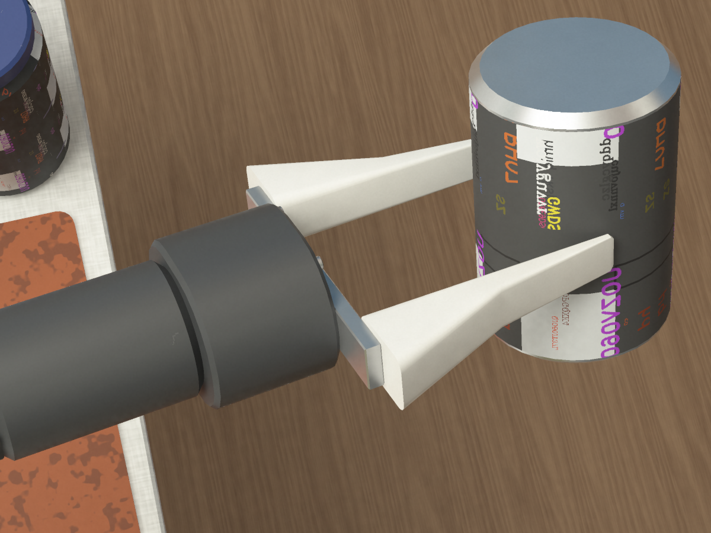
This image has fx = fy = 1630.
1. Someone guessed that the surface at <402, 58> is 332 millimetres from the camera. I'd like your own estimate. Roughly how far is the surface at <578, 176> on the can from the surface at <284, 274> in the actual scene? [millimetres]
106
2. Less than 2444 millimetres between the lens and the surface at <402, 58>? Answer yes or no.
yes
